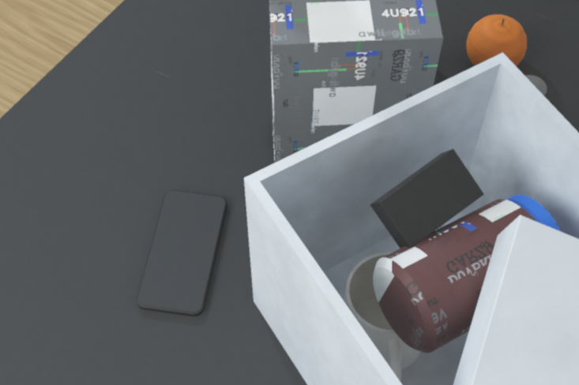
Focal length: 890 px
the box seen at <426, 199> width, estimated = 5 centimetres.
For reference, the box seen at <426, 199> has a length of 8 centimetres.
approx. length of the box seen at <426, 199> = 8 centimetres.
